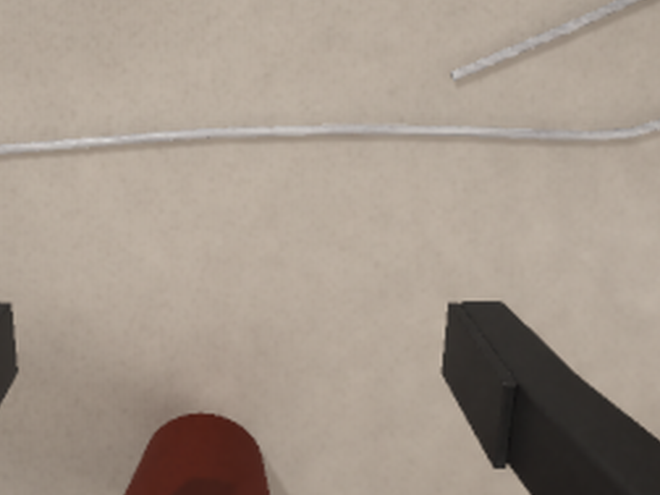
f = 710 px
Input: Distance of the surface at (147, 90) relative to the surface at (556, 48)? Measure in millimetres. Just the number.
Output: 135
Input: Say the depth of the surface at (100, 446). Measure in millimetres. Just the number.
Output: 285
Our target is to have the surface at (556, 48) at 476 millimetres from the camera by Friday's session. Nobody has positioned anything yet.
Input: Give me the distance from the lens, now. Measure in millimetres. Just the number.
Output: 243
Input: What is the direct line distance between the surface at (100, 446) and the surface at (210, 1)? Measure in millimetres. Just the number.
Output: 180
